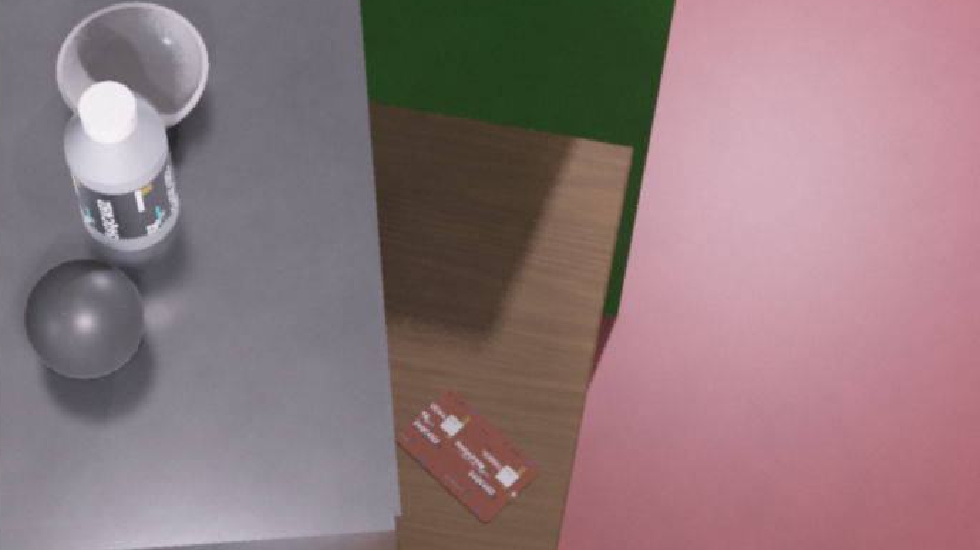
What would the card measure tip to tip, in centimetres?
Roughly 8 cm at its longest.
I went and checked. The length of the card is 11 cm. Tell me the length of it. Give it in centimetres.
No need to estimate: it's 11 cm.
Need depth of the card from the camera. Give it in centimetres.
It's 213 cm away.
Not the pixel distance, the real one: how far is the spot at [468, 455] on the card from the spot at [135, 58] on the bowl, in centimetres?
Straight line: 49 cm.
